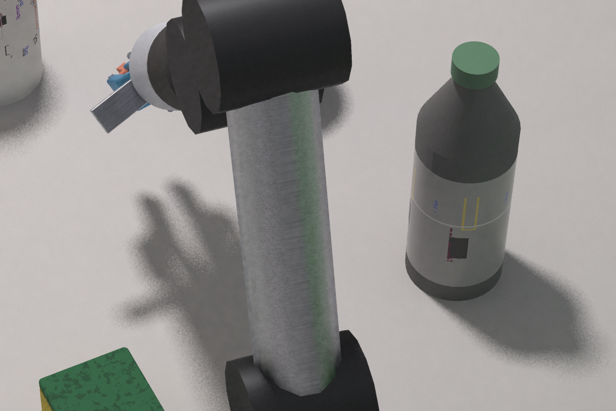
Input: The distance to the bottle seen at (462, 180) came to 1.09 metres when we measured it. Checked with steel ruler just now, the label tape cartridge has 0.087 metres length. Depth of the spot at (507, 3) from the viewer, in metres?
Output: ~1.31 metres
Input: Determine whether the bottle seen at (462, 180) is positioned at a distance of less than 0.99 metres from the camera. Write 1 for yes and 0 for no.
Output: 0
